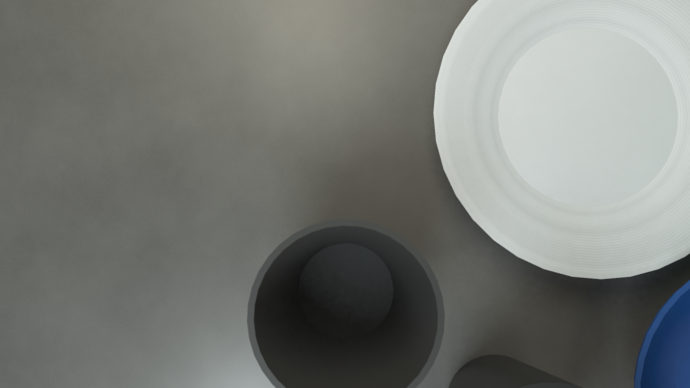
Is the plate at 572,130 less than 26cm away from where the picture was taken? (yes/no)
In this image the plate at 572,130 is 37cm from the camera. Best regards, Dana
no

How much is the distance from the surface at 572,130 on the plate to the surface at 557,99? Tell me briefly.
2cm

